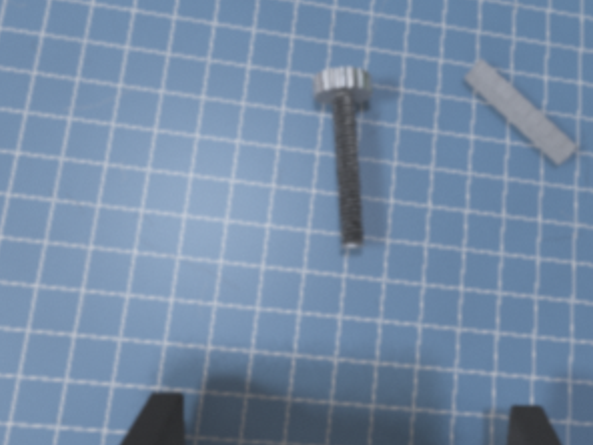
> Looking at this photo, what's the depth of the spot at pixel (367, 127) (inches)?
approximately 6.4 inches
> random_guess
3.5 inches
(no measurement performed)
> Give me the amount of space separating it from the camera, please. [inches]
approximately 6.4 inches
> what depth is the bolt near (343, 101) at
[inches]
approximately 6 inches
